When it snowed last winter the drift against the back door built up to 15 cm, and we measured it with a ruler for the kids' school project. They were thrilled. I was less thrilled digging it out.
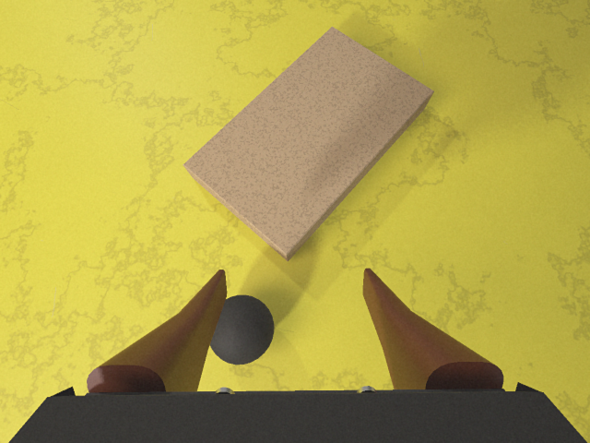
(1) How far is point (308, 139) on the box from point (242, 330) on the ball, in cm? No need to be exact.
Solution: 13 cm
